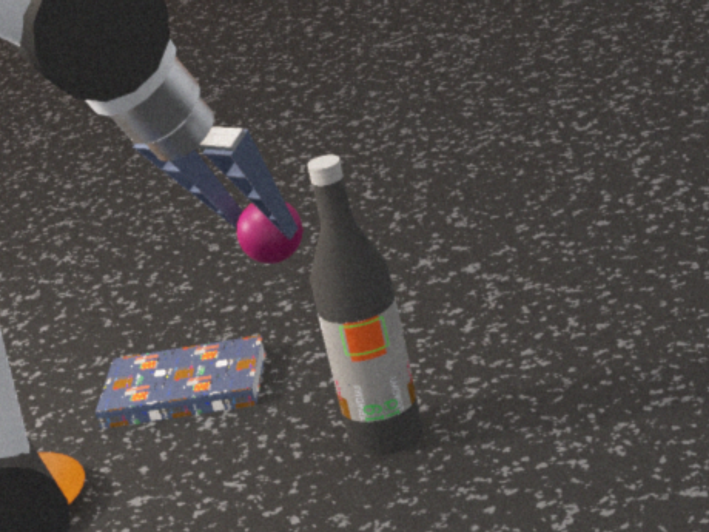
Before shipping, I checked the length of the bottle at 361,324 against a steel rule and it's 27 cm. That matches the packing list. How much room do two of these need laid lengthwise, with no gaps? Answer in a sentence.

That would be 54 cm.

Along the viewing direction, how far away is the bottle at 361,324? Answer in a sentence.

The camera is 160 cm from the bottle at 361,324.

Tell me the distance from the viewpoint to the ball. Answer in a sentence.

The camera is 143 cm from the ball.

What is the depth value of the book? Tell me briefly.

182 cm from the camera.

